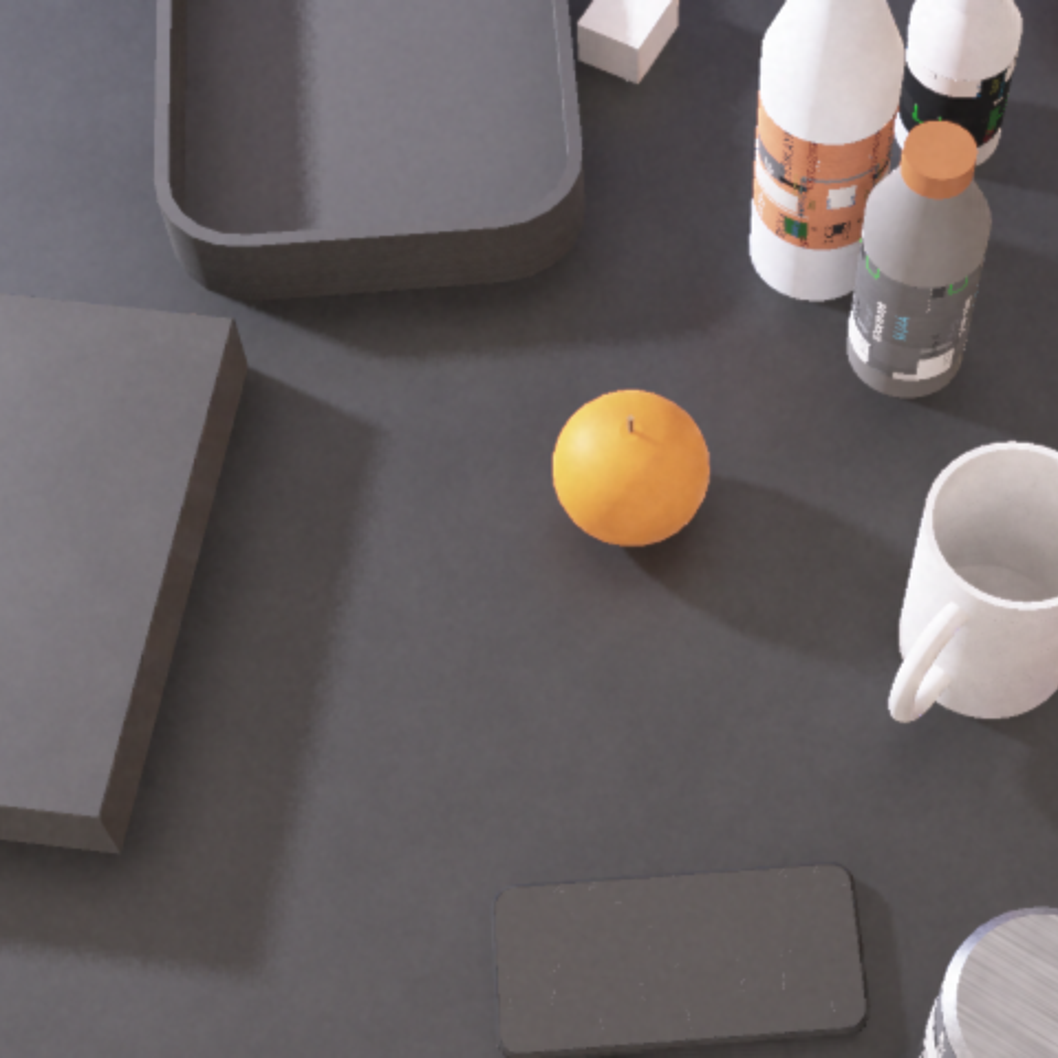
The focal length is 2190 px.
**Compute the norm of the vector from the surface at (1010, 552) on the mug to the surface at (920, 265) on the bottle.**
5.1 in

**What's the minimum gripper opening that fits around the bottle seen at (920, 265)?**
2 in

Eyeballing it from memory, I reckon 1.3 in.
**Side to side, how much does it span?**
2 in

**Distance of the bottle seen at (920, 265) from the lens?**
35.9 in

